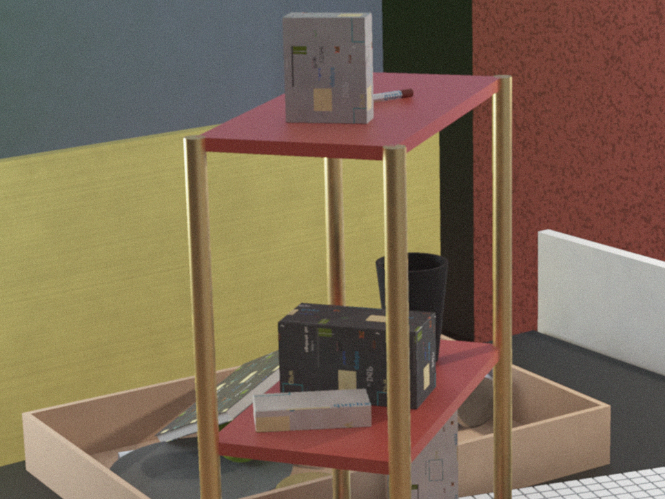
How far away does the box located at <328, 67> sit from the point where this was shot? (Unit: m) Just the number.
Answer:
1.55
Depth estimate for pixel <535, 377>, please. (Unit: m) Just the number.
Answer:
2.36
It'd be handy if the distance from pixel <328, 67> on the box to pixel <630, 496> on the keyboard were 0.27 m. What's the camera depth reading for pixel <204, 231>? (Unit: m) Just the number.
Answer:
1.54
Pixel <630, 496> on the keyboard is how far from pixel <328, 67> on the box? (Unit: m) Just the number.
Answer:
0.8
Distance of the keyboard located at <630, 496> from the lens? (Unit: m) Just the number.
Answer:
2.13
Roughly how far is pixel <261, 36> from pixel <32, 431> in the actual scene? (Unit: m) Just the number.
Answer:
3.35
